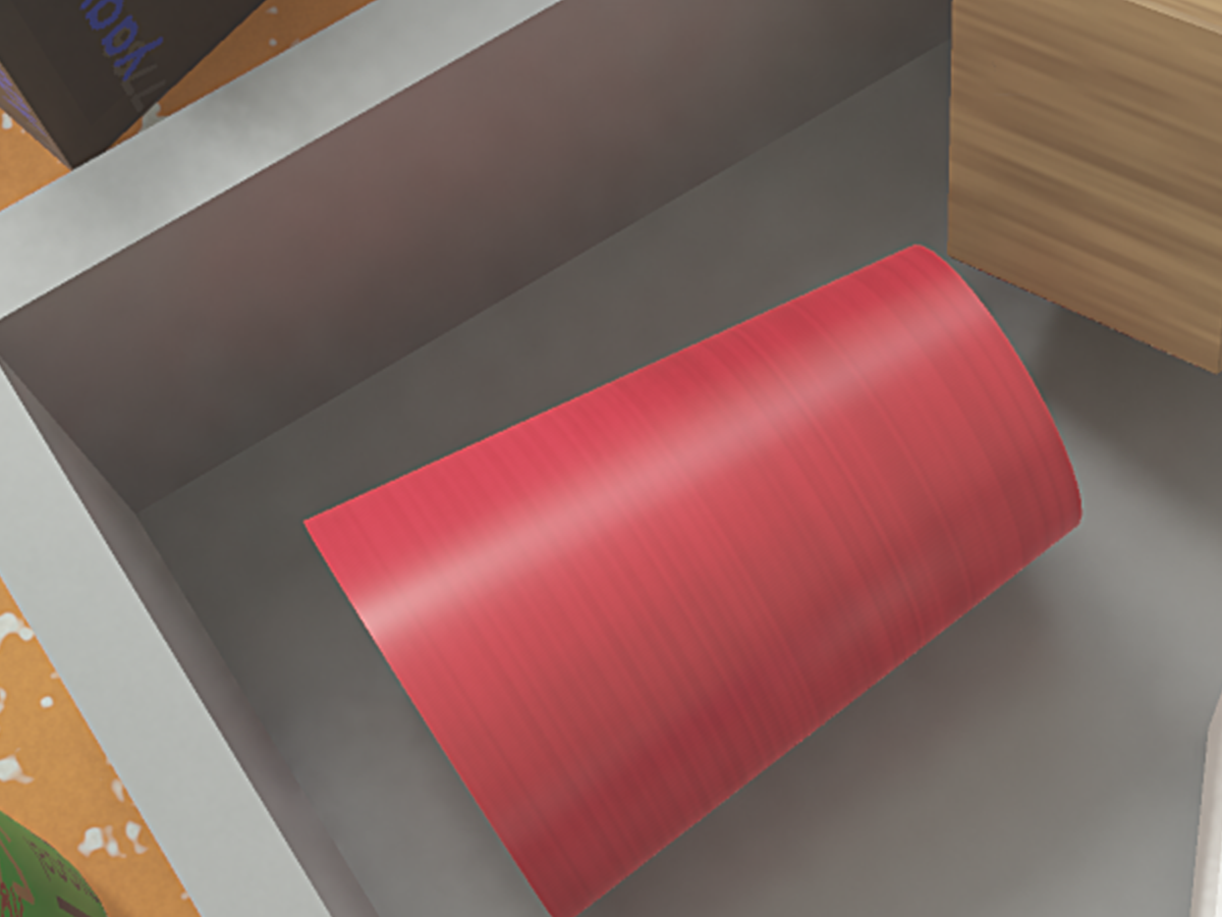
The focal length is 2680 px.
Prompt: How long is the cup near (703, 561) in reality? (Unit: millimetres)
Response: 96

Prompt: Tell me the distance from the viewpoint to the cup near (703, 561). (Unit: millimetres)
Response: 362

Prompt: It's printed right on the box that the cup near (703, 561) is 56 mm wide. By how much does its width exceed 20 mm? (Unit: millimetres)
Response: 36

